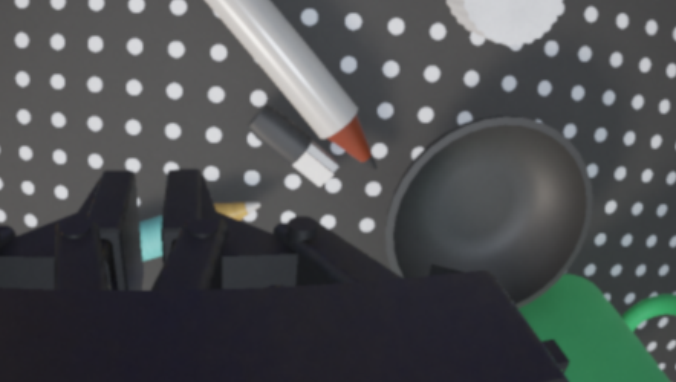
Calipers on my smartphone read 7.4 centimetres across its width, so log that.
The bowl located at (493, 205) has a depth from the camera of 24.4 centimetres.
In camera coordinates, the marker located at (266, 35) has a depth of 19.3 centimetres.
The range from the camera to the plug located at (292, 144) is 21.7 centimetres.
